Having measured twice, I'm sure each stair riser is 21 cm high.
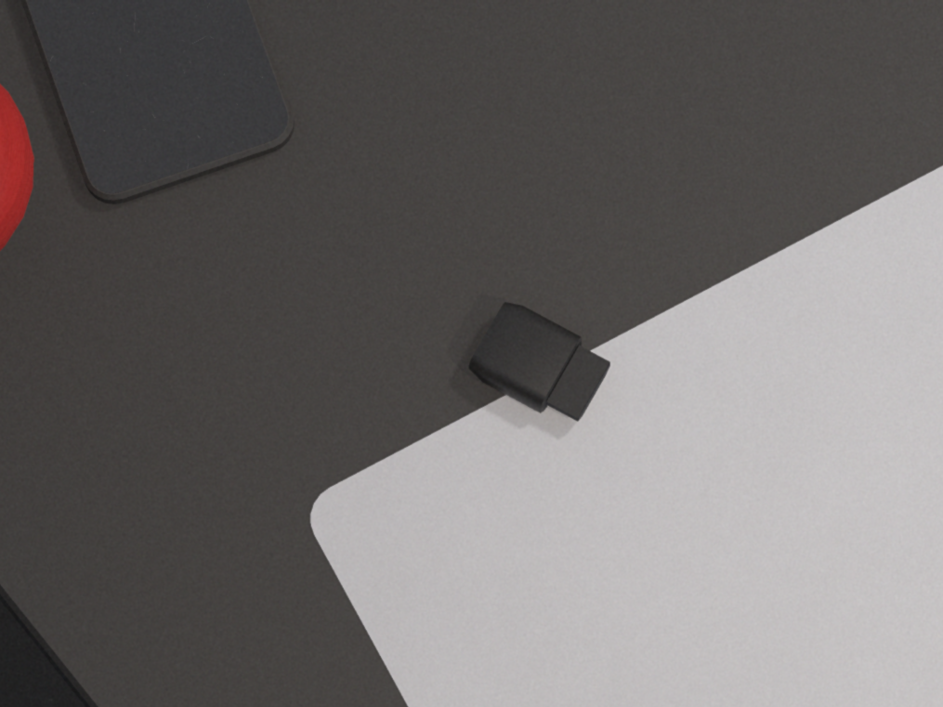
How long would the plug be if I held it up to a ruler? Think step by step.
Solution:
Distance ≈ 164.1 cm
Endpoints: (485, 334), (595, 393)
Span in the image = sqrt((595 - 485)^2 + (393 - 334)^2) = 125 px
Focal length ≈ 4750 px
Actual span = distance * span in the image / focal length = 164.1 * 125 / 4750 = 4.3 cm
